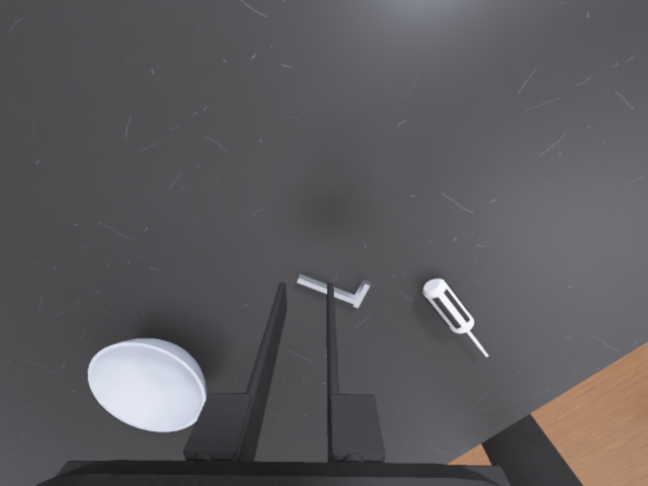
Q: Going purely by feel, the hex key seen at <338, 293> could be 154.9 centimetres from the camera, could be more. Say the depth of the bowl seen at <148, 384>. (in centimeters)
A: 27.5 centimetres.
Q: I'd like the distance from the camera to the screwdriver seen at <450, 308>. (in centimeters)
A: 21 centimetres.
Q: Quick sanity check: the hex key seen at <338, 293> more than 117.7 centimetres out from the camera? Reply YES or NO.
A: NO.
